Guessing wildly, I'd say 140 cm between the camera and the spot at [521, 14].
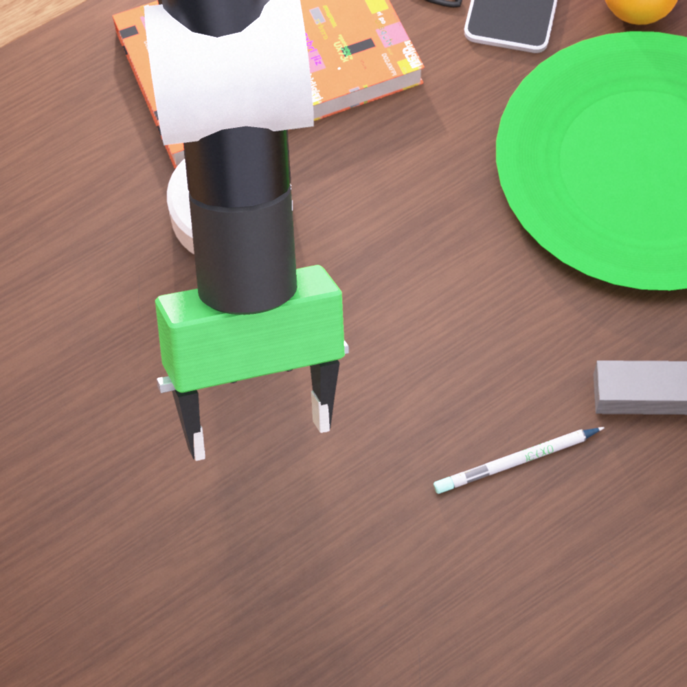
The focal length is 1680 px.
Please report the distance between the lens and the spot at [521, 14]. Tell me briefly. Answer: Looks like 143 cm.
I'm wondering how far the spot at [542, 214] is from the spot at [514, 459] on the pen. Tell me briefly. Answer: Just about 21.2 cm.
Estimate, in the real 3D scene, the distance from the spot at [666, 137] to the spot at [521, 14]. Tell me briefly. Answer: They're about 16.8 cm apart.
